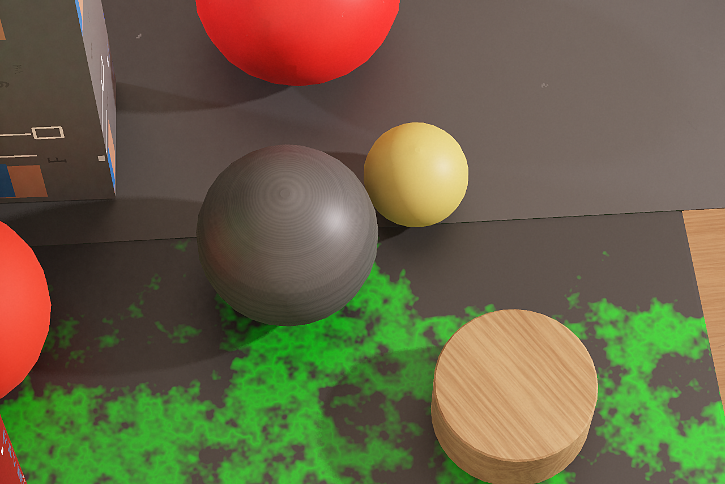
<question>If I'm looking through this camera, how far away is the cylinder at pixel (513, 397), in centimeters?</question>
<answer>78 cm</answer>
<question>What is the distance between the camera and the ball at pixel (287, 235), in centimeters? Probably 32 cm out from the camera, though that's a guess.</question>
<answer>76 cm</answer>
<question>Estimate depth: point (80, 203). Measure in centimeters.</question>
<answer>84 cm</answer>
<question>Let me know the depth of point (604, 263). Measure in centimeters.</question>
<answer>83 cm</answer>
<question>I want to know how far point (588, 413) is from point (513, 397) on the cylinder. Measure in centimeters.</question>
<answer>3 cm</answer>
